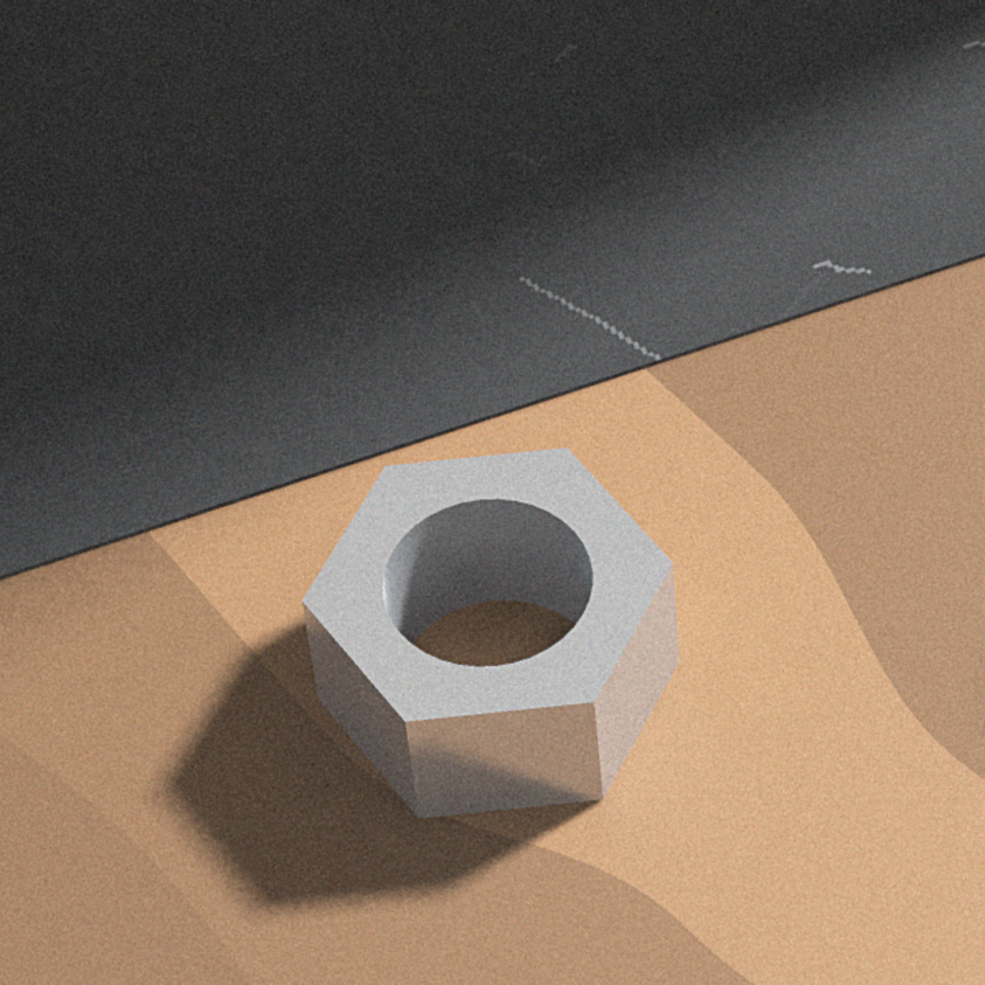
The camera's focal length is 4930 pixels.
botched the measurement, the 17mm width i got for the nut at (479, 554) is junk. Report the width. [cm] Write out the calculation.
Distance from the camera ≈ 49.4 cm
Edge pixels: (311, 651), (675, 614)
Apparent size = √((675 − 311)² + (651 − 614)²) = 366 px
Physical size = distance from the camera × apparent size ÷ focal length = 49.4 × 366 ÷ 4930 = 3.7 cm
